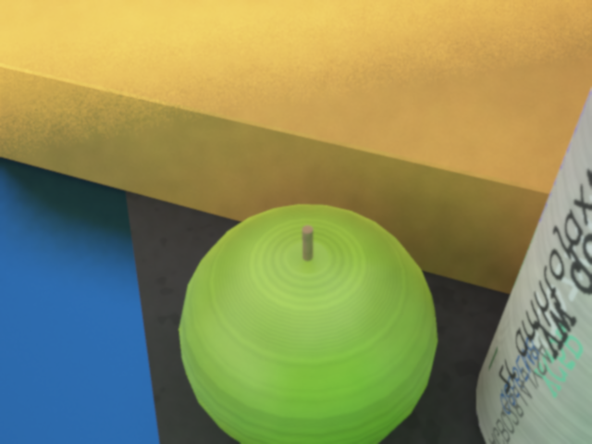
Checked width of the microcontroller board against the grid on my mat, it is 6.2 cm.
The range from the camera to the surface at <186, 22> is 25.1 cm.
